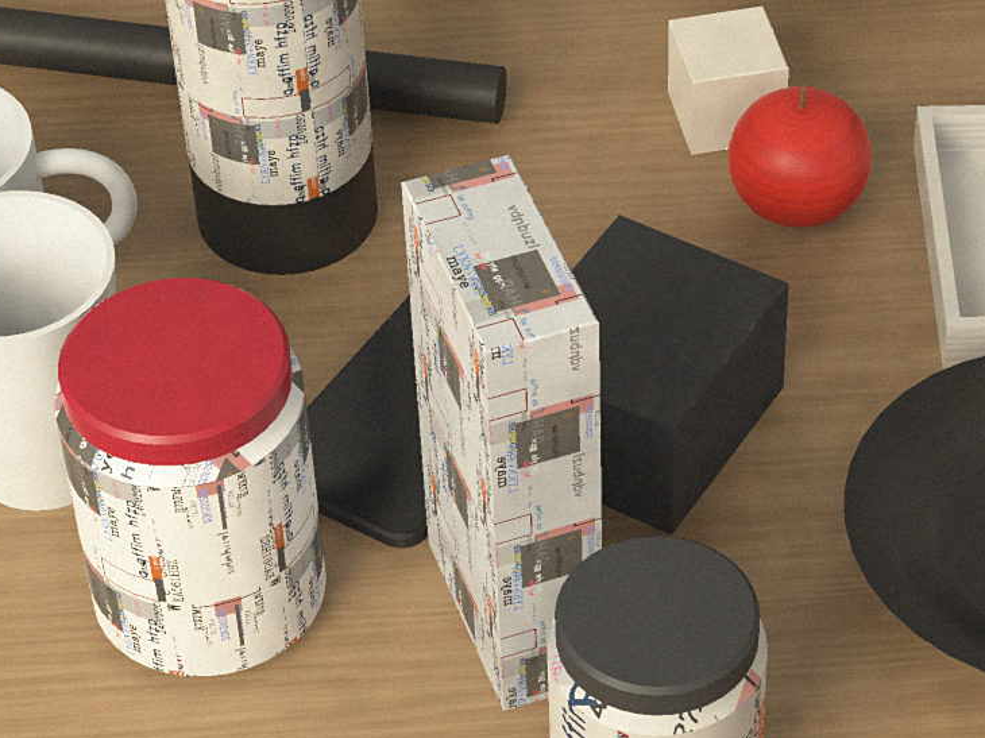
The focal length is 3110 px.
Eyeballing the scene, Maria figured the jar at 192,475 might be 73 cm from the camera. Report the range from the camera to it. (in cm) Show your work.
Real size: about 14.8 cm
Edge pixels: (165, 280), (212, 675)
Size in pixels = sqrt((212 - 165)^2 + (675 - 280)^2) = 398 px
Depth = focal length * real size / size in pixels = 3110 * 14.8 / 398 = 115.6 cm
